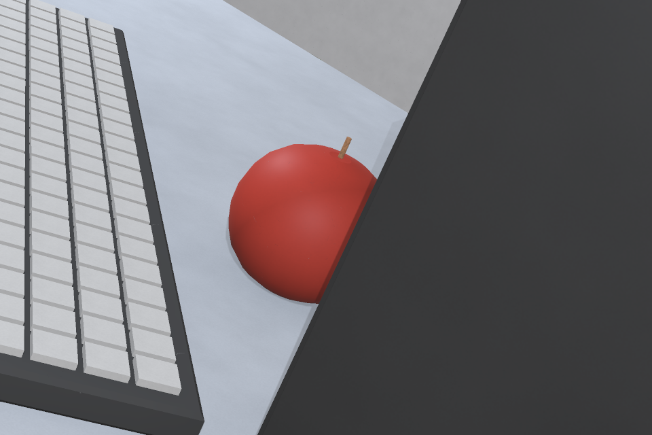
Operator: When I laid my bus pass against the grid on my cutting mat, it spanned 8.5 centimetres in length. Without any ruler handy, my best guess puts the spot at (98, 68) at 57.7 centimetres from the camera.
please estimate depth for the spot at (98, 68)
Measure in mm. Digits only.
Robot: 733
